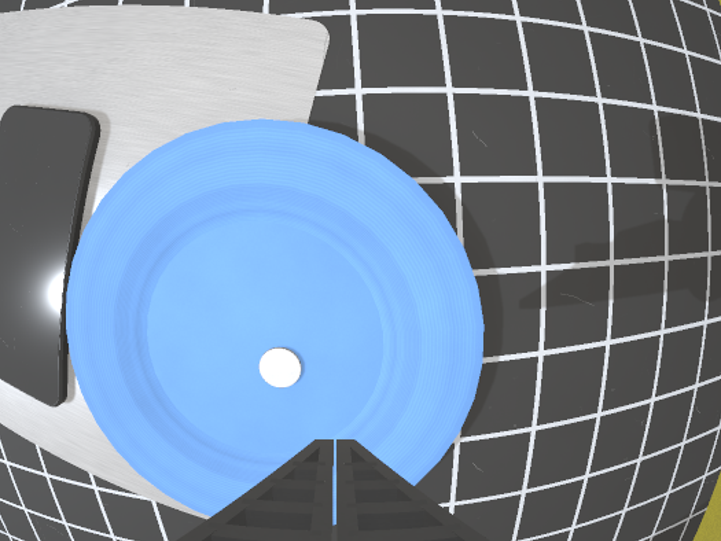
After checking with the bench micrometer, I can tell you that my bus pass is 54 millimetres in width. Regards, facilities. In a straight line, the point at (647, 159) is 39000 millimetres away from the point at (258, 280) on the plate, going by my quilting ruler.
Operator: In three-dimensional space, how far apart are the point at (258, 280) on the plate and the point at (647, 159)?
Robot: That 39000 millimetres doesn't fit this picture. I'd estimate 208 millimetres.
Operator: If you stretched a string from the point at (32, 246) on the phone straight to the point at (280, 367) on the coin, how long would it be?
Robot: 144 millimetres
